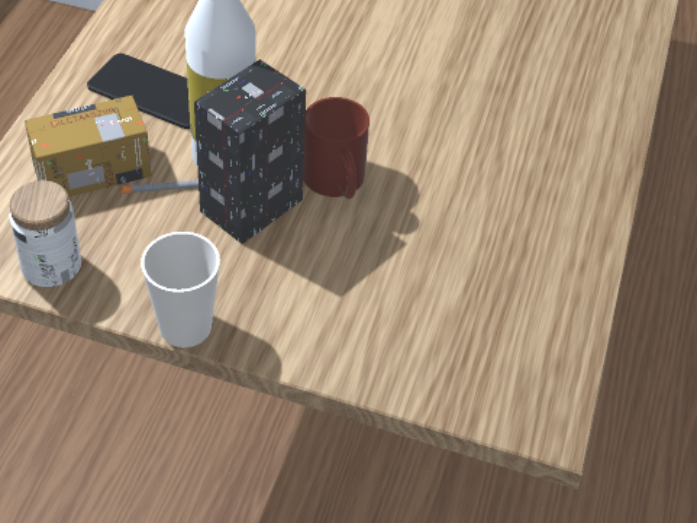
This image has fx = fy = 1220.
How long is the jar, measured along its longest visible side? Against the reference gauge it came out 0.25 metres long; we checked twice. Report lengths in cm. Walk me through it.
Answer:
Actual span ≈ 25.0 cm (from the question)
There's nothing to calculate: the length is 25.0 cm.
